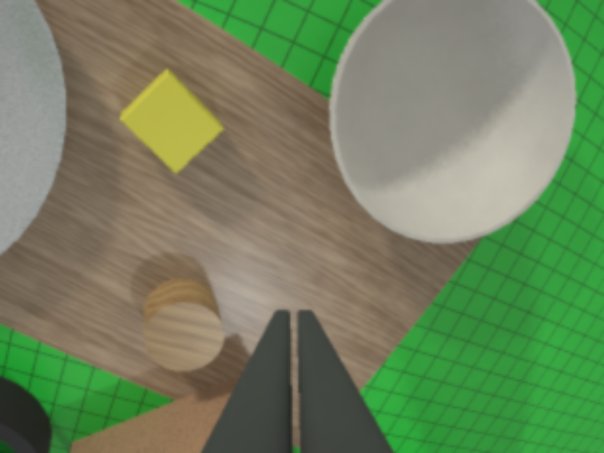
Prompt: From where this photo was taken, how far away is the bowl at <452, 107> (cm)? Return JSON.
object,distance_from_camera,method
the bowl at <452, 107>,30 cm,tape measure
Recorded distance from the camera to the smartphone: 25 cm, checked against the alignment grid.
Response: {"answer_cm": 30}

